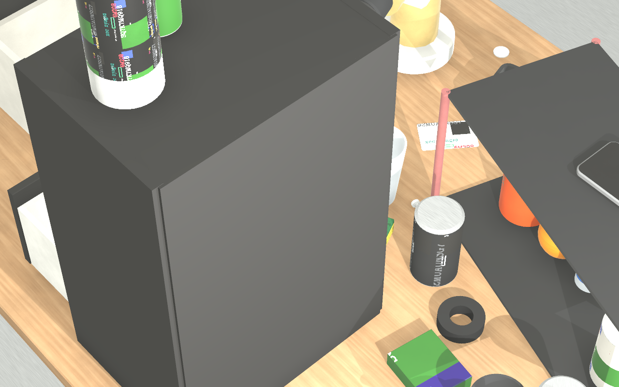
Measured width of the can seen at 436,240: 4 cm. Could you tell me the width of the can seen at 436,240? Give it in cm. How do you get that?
Physical size ≈ 4.0 cm (your figure)
There's nothing to calculate: the width is 4.0 cm.
